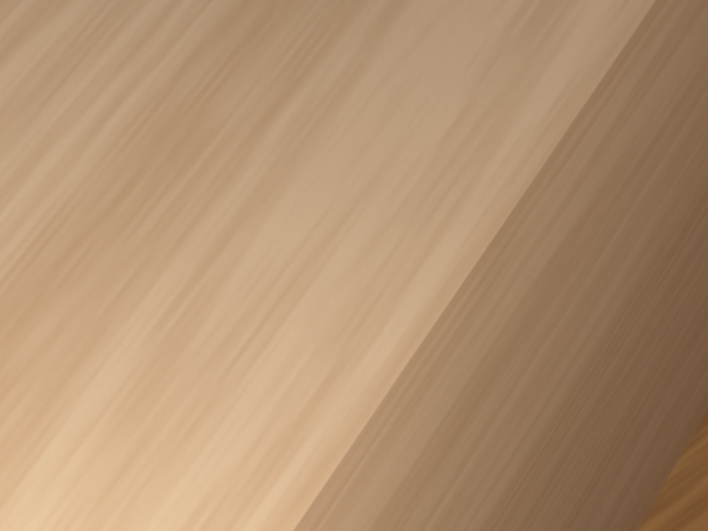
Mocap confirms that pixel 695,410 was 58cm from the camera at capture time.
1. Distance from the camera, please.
You said it's 58cm.
